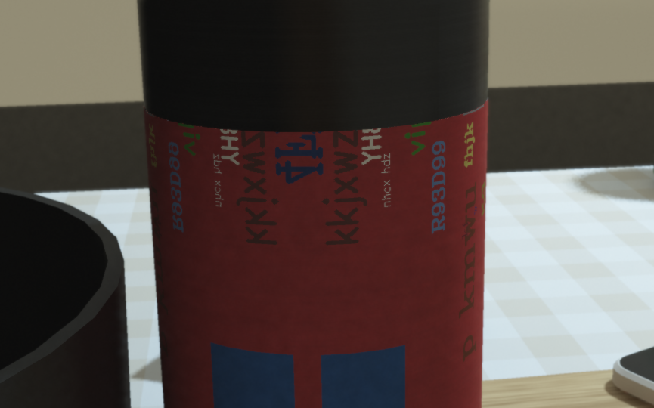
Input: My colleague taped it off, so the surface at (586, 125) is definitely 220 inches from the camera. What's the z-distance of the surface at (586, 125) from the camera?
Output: 220 inches.
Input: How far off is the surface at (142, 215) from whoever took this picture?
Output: ~32 inches.
